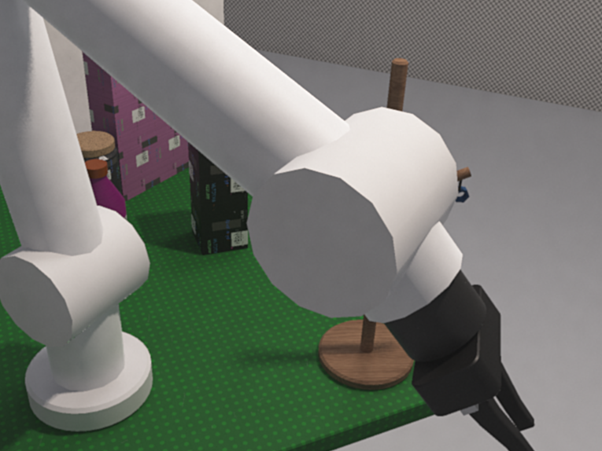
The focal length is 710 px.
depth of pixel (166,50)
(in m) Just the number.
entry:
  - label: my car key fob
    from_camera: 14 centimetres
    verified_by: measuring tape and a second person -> 0.482
